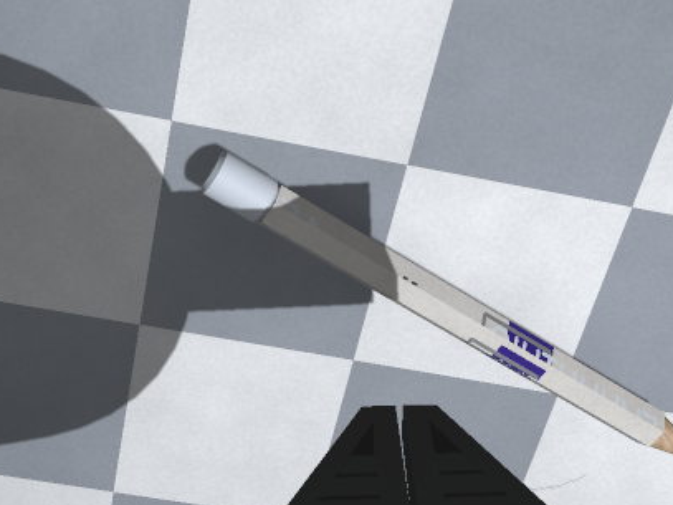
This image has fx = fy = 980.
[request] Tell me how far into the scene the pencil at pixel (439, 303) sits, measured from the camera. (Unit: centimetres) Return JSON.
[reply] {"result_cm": 19.3}
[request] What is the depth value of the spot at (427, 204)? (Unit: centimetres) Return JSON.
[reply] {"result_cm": 19.2}
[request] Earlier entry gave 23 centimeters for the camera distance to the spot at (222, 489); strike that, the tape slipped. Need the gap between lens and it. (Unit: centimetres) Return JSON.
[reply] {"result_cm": 22.3}
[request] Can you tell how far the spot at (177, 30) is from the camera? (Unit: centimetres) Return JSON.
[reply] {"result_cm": 17.4}
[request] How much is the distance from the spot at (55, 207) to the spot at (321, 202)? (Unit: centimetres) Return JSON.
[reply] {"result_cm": 5.2}
